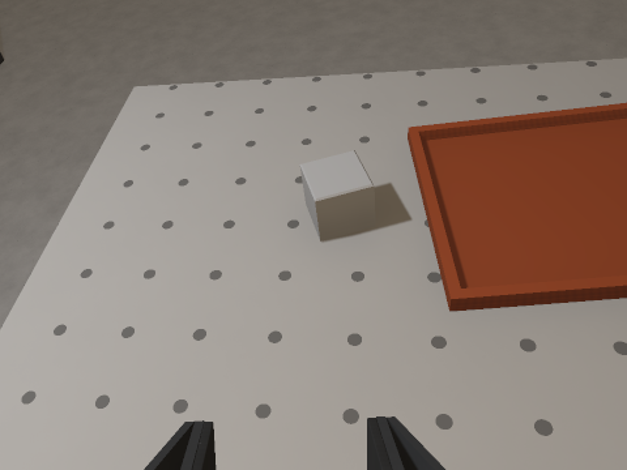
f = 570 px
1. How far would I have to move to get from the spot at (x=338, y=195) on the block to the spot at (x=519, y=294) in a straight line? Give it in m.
0.127 m
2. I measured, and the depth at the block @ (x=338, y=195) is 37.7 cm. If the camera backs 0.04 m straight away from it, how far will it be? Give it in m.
0.417 m
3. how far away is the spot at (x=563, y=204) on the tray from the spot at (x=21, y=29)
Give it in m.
2.371 m
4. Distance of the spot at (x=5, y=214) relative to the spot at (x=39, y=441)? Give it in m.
1.274 m
